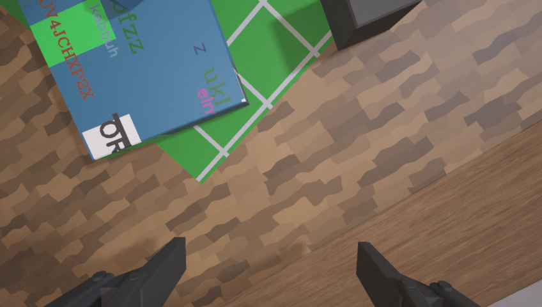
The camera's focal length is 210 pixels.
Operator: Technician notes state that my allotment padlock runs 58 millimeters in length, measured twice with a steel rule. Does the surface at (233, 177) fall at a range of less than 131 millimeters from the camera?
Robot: no
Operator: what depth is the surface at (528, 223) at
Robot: 844 millimeters
